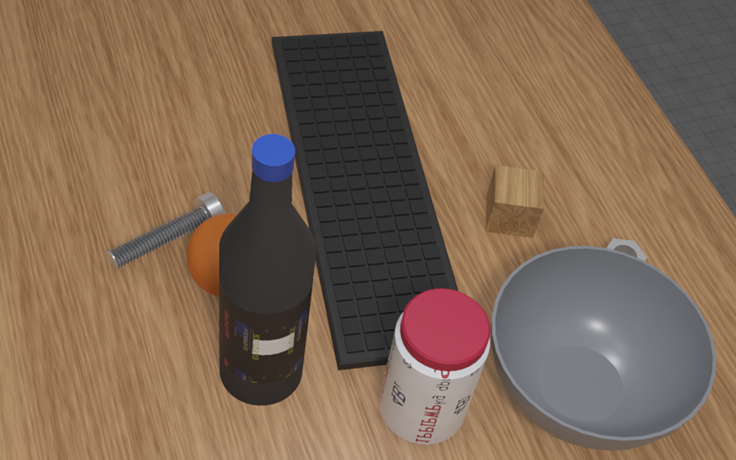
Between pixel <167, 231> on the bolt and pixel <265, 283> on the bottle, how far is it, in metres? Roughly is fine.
approx. 0.25 m
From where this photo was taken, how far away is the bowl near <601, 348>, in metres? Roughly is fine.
approx. 1.06 m
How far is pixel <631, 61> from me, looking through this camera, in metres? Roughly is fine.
approx. 2.35 m
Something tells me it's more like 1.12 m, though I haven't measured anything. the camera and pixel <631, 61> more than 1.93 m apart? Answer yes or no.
yes
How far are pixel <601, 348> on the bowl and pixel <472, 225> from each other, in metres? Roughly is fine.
approx. 0.18 m
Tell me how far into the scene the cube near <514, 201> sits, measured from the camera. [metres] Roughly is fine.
approx. 1.1 m
